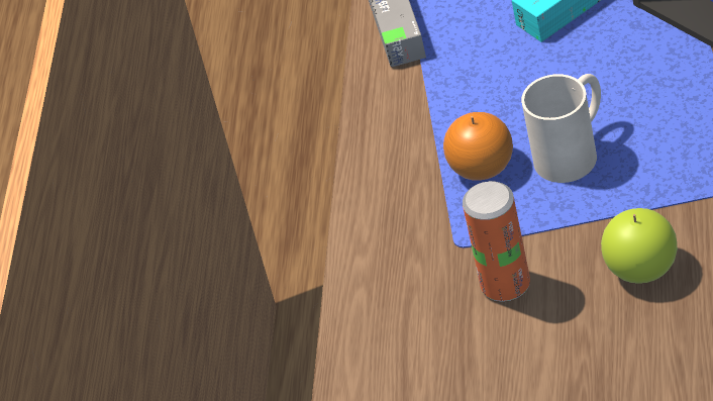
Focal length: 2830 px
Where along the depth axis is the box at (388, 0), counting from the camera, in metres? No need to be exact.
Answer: 3.3 m
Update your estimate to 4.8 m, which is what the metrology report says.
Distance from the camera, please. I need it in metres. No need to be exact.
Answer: 4.8 m
